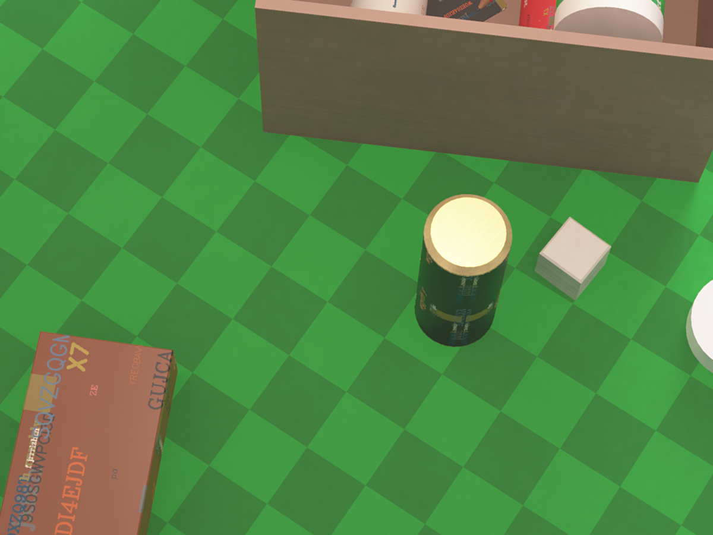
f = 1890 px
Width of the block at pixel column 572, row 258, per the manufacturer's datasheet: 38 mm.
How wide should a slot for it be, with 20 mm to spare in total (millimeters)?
58 mm
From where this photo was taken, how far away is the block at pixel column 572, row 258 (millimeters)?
about 1234 mm
